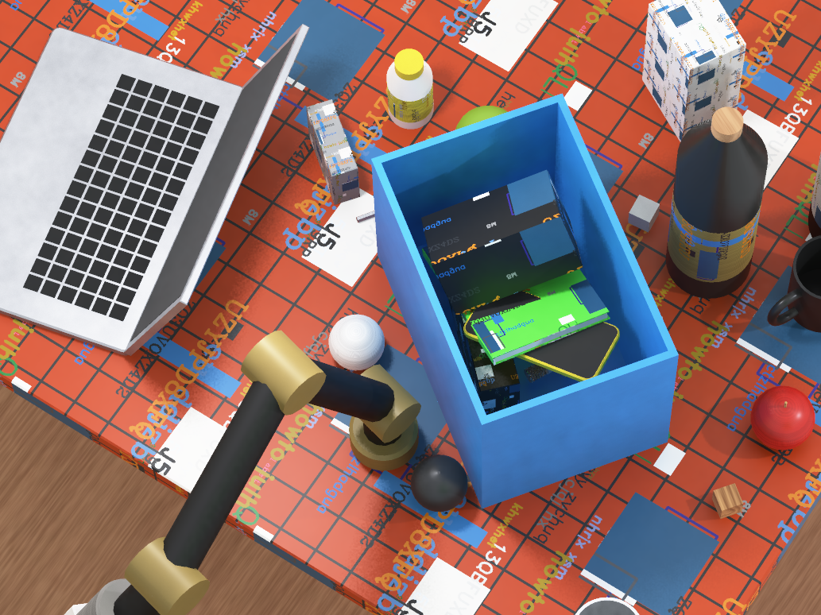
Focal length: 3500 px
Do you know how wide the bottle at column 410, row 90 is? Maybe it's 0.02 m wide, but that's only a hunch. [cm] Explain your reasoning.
Depth ≈ 359.8 cm
Edge pixels: (387, 88), (432, 88)
Span in pixels = 432 − 387 = 45 px
True span = depth × span in pixels / focal length = 359.8 × 45 / 3500 = 4.6 cm
